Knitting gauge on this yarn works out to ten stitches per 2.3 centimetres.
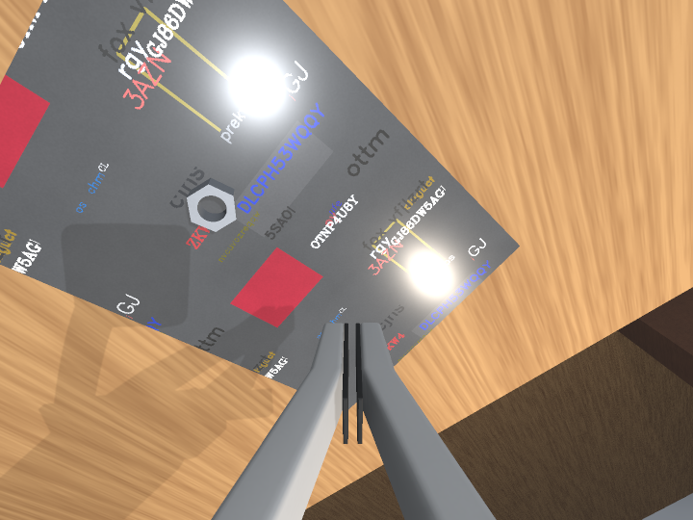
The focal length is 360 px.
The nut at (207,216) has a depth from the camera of 13.8 centimetres.
